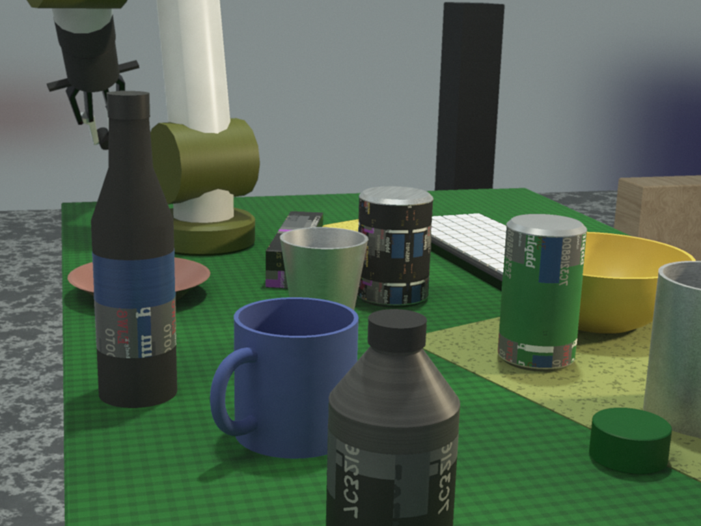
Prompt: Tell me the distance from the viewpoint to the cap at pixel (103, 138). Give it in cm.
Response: 142 cm

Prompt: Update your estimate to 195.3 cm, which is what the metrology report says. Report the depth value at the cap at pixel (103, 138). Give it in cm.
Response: 195.3 cm

